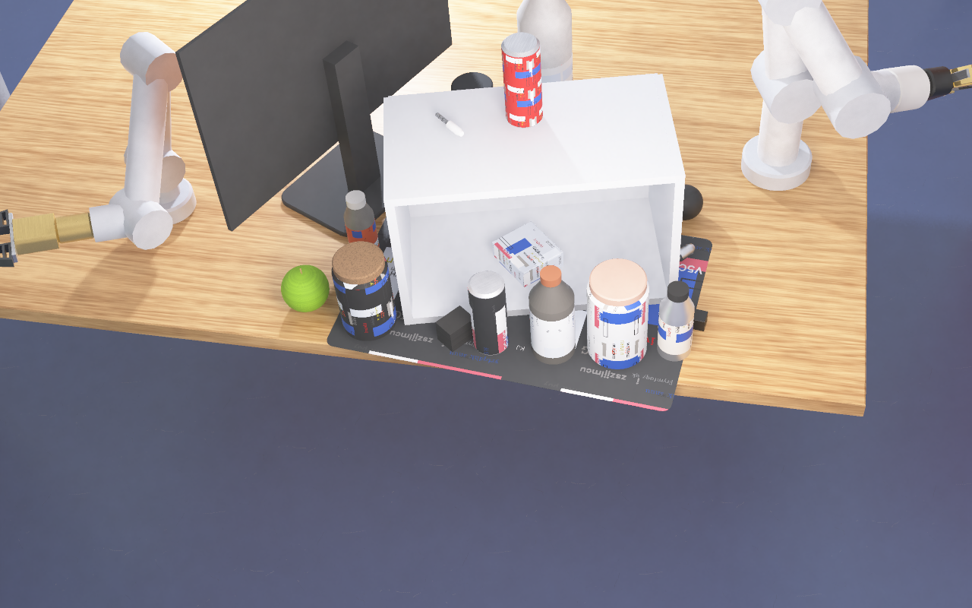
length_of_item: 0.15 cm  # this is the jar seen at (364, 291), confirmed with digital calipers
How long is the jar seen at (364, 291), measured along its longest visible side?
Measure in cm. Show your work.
0.15 cm can't be right, so I'll go by the picture.
Depth ≈ 192.0 cm
Edge pixels: (354, 241), (372, 339)
Span in pixels = √((372 − 354)² + (339 − 241)²) = 100 px
Focal length ≈ 1310 px
Actual span = depth × span in pixels ÷ focal length = 192.0 × 100 ÷ 1310 = 14.7 cm
